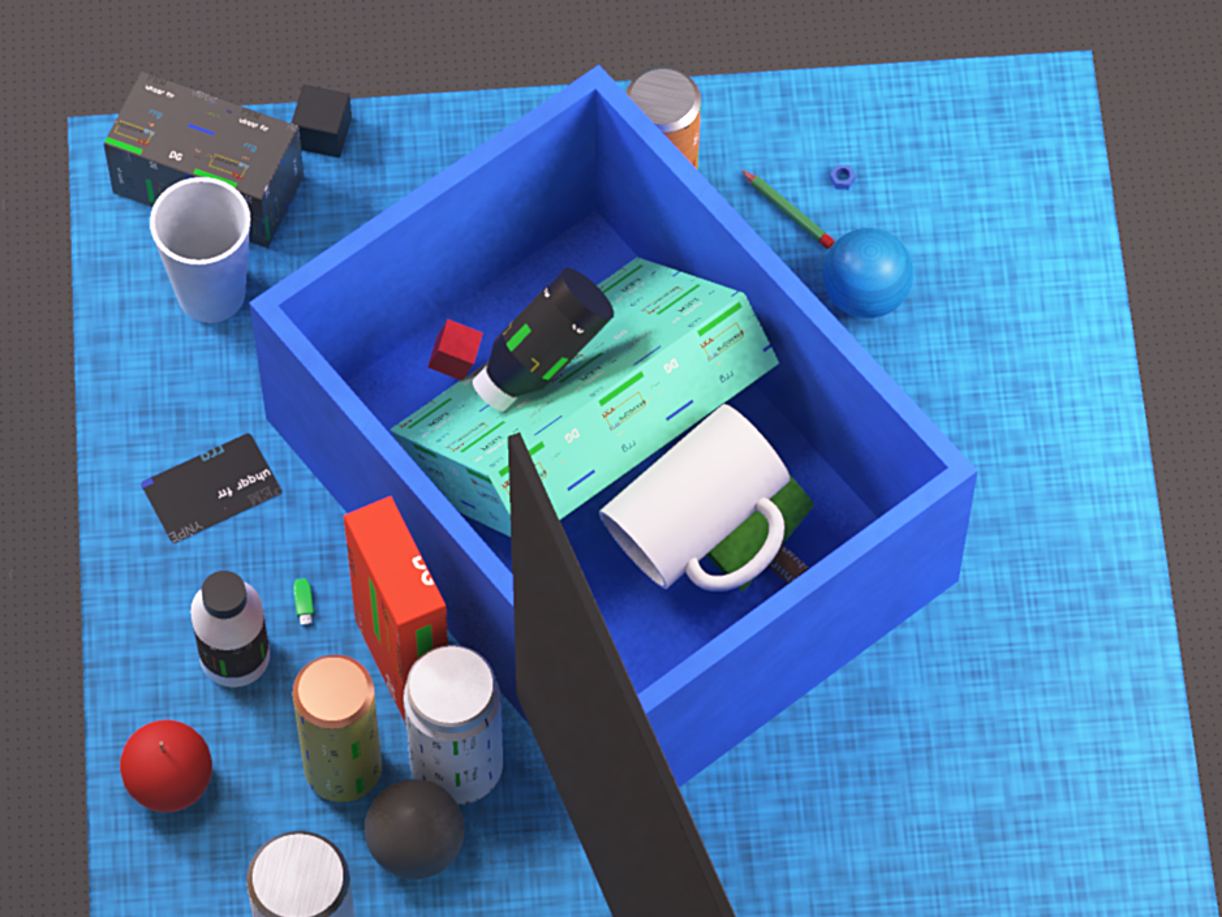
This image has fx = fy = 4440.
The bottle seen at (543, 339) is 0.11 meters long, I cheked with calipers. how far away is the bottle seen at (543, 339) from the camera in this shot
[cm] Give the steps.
Real span = 11.0 cm (your figure)
Endpoints: (485, 398), (595, 286)
Span in pixels = √((595 - 485)² + (398 - 286)²) = 157 px
Depth = focal length × real span / span in pixels = 4440 × 11.0 / 157 = 311.1 cm
